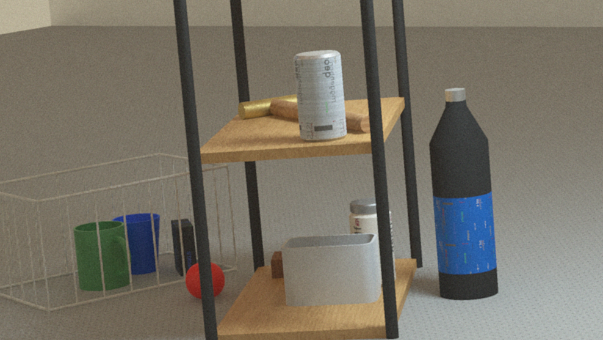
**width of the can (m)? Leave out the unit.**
0.06

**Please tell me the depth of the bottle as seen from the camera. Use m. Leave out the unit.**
2.99

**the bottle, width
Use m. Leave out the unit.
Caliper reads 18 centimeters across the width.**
0.18

